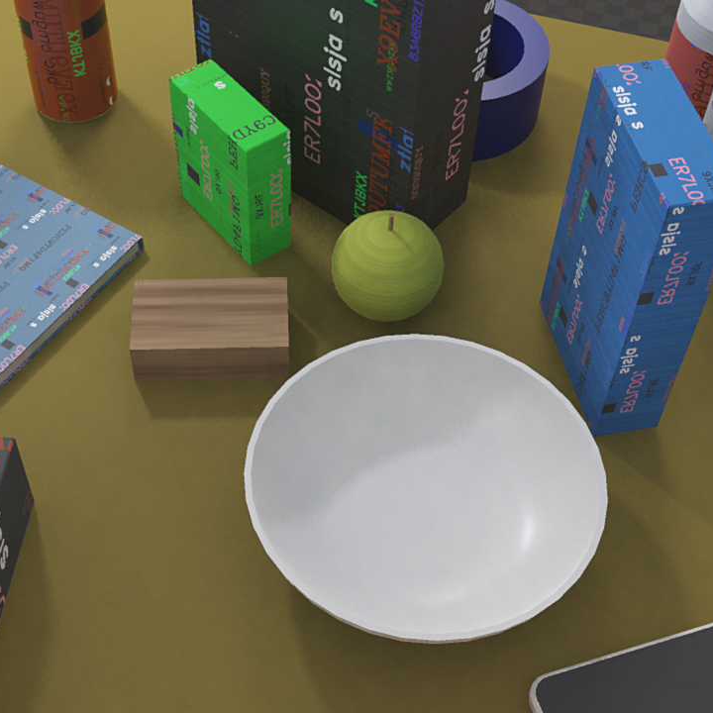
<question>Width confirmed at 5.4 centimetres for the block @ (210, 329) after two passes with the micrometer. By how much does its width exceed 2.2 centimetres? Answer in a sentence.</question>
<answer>That would be 3.2 centimetres.</answer>
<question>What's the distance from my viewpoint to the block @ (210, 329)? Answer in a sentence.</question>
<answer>The distance between the lens and the block @ (210, 329) is 64.1 centimetres.</answer>
